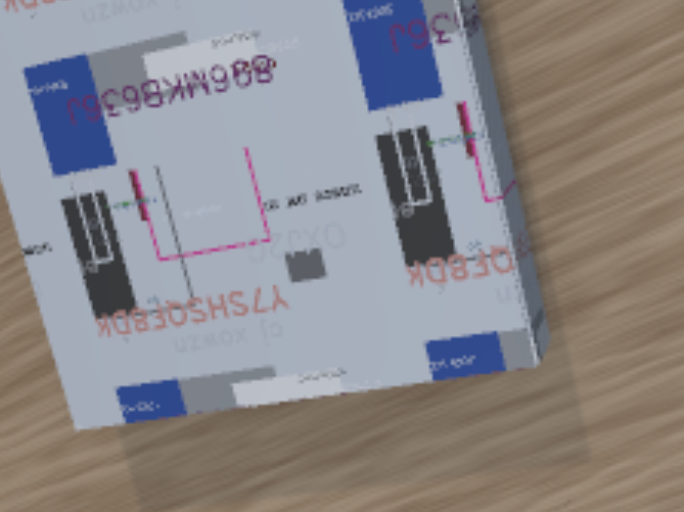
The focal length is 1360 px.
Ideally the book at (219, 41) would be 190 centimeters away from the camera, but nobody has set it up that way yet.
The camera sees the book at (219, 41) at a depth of 36.3 centimeters.
